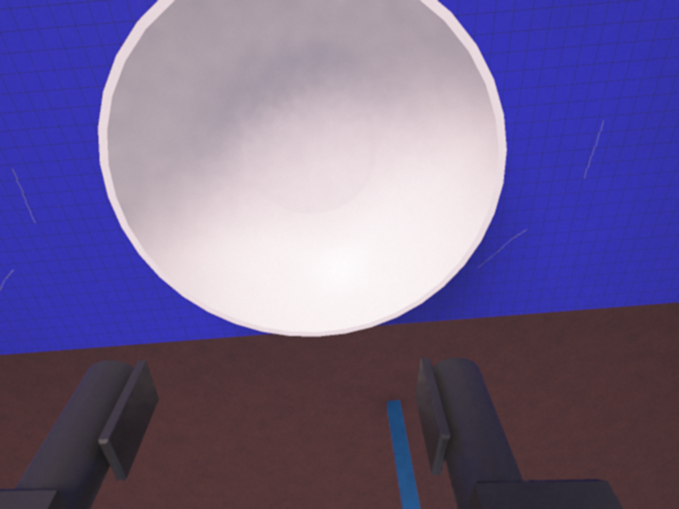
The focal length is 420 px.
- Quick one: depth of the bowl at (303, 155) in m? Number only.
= 0.212
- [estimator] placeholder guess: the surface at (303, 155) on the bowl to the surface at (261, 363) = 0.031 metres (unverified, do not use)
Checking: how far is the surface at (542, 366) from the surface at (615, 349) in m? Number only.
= 0.231
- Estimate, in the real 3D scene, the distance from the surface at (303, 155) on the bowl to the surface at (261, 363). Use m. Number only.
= 1.225
